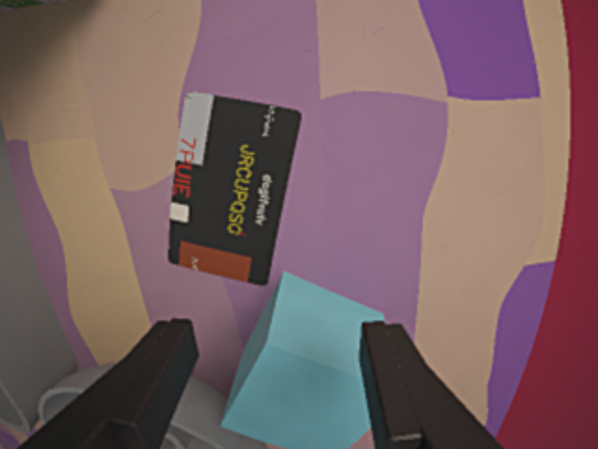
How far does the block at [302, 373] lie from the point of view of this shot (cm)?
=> 11.1 cm
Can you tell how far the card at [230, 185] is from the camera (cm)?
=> 14.8 cm
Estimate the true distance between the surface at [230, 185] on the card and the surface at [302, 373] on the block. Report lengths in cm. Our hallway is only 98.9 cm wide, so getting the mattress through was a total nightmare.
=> 8.7 cm
